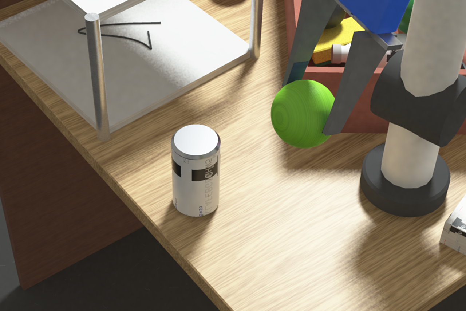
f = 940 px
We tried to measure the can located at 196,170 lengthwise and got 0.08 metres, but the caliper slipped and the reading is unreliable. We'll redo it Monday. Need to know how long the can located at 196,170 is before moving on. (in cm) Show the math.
Depth ≈ 128.2 cm
Endpoints: (195, 124), (195, 216)
Apparent span = 216 − 124 = 92 px
Physical span = depth × apparent span / focal length = 128.2 × 92 / 940 = 12.5 cm
